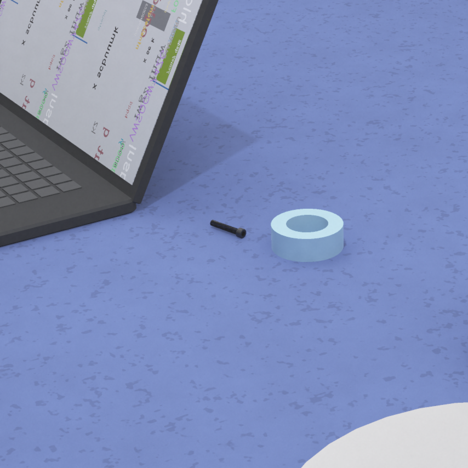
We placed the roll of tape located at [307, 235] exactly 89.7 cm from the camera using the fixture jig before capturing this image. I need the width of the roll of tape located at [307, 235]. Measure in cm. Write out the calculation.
Distance from the camera: about 89.7 cm (given)
Opposite edges: (271, 235), (343, 235)
Size in pixels = 343 - 271 = 72 px
Focal length: about 1420 px
True size = distance from the camera * size in pixels / focal length = 89.7 * 72 / 1420 = 4.5 cm
